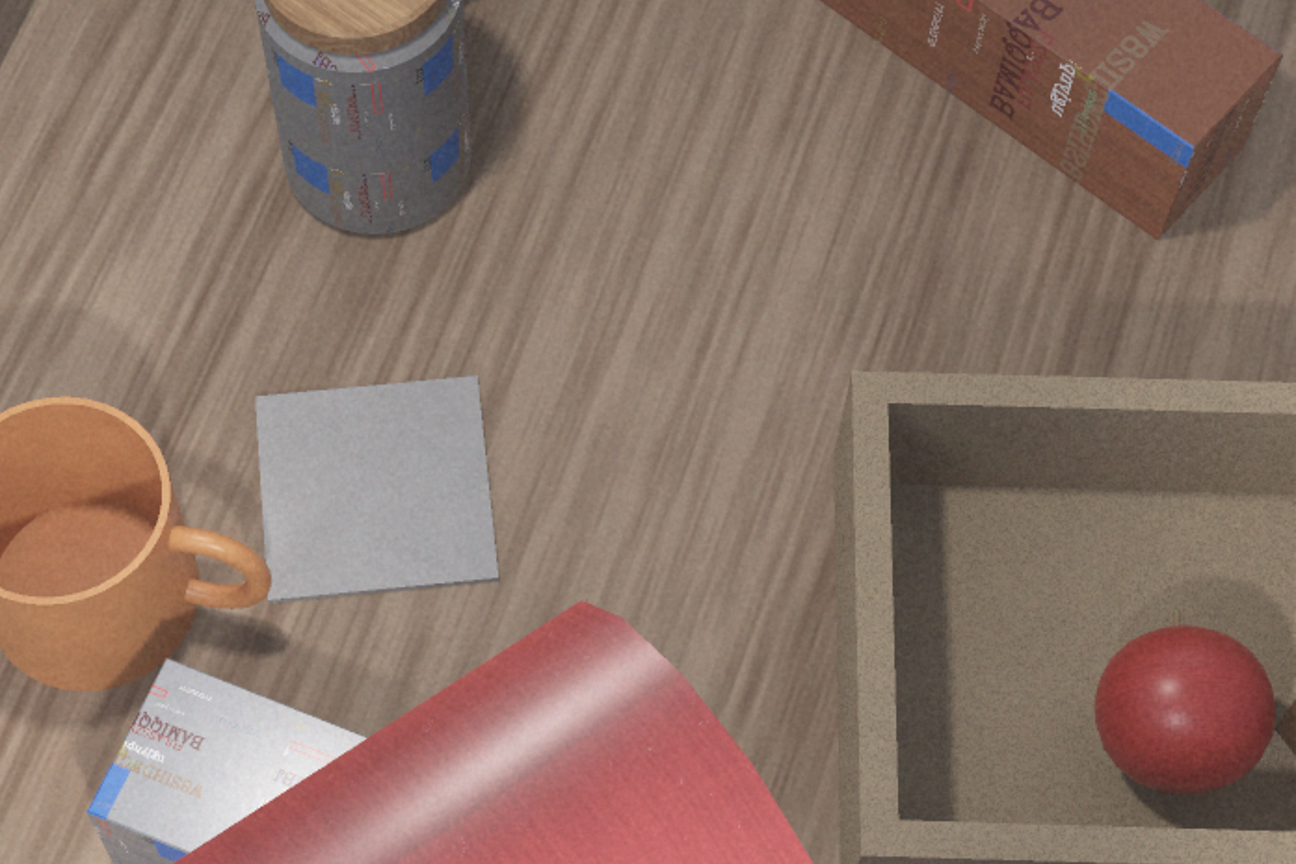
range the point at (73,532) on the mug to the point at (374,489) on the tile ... 0.13 m.
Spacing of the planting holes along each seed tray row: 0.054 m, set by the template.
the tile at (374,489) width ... 0.09 m.
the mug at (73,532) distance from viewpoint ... 1.07 m.
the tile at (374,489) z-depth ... 1.08 m.
